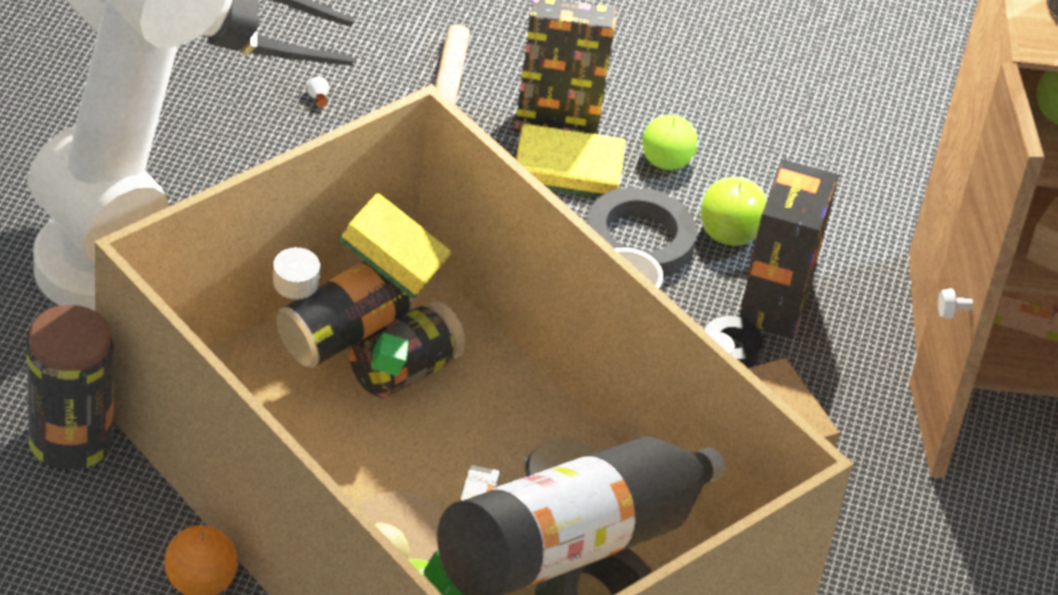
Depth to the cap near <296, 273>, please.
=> 9 feet
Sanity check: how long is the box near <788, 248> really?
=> 0.6 feet
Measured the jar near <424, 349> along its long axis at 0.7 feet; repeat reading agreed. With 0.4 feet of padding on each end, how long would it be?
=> 1.5 feet
